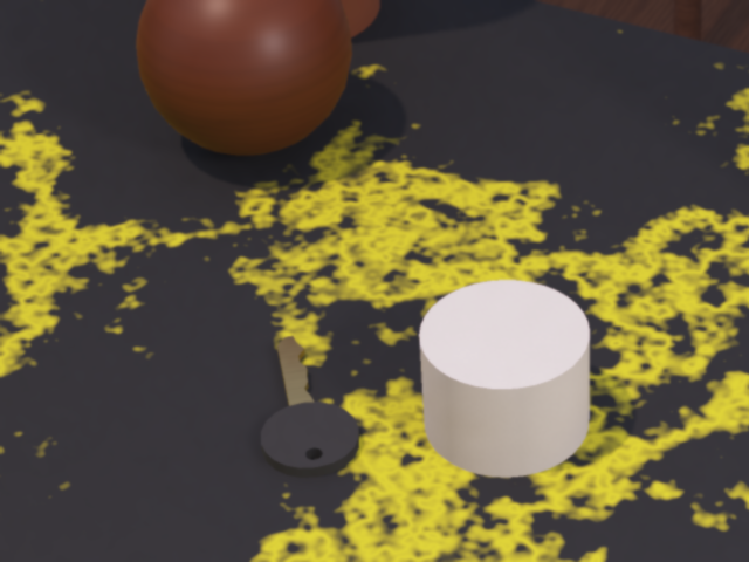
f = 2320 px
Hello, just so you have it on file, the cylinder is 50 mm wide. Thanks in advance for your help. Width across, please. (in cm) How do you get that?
Physical size = 5.0 cm (given)
No estimate is needed, so the answer is 5.0 cm.
